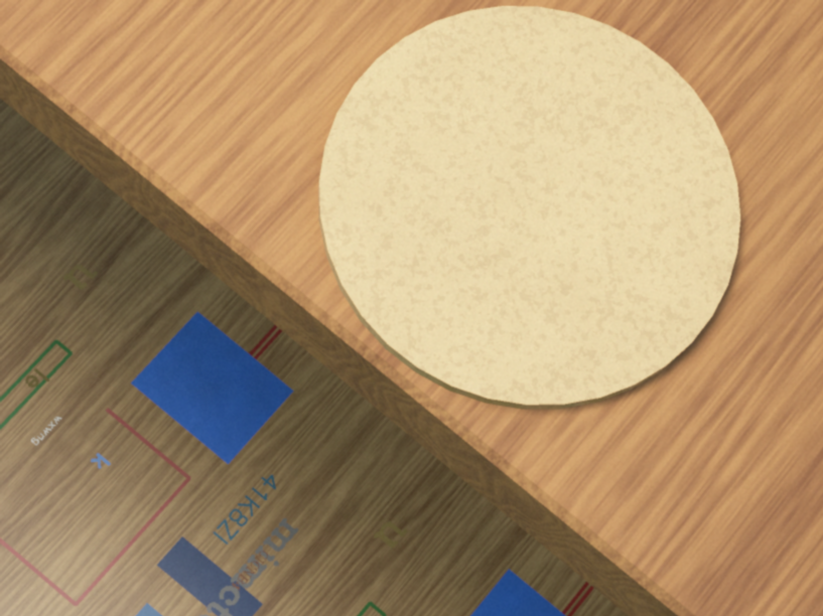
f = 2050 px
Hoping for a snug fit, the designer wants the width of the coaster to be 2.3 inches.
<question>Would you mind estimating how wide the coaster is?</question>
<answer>Something like 3.8 inches.</answer>
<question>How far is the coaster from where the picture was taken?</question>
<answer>It's 18.1 inches away.</answer>
